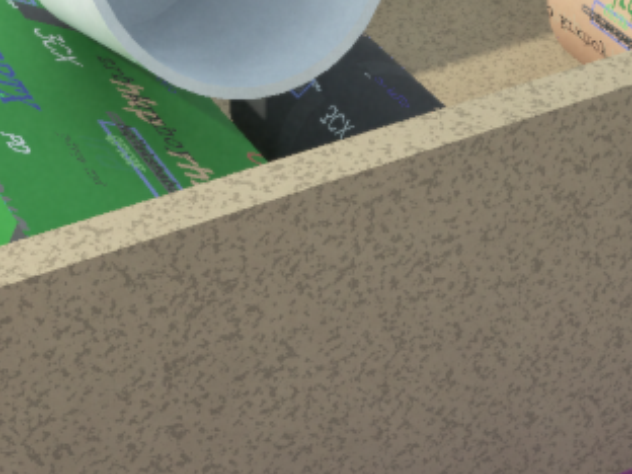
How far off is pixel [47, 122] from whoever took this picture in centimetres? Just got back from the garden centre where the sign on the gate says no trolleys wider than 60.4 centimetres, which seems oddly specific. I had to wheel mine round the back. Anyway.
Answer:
About 42.8 centimetres from the camera.
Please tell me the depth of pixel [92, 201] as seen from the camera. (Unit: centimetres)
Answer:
It's roughly 39.6 centimetres from the lens.
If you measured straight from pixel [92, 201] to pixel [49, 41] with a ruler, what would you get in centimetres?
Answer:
Straight line: 10.3 centimetres.
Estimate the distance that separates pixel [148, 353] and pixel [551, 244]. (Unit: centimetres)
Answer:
Straight line: 9.8 centimetres.
